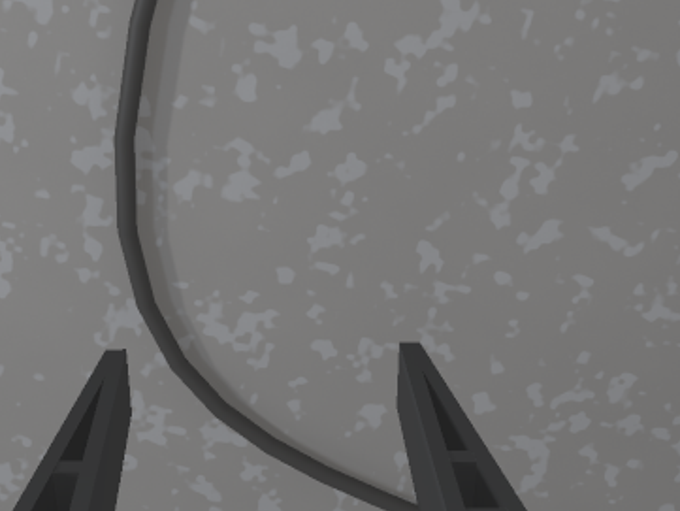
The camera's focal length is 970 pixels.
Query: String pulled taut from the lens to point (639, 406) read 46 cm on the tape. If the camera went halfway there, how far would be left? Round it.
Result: Going by the figure you gave, it's 23 cm.
